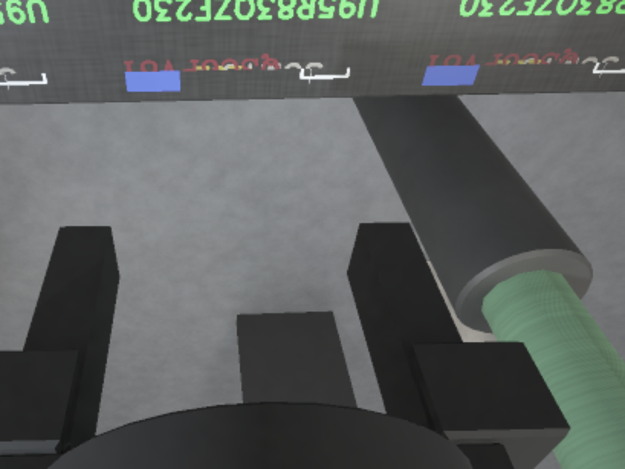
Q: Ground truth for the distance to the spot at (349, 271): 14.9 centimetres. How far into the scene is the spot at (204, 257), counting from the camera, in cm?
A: about 157.5 centimetres
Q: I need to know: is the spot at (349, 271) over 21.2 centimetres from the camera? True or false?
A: false
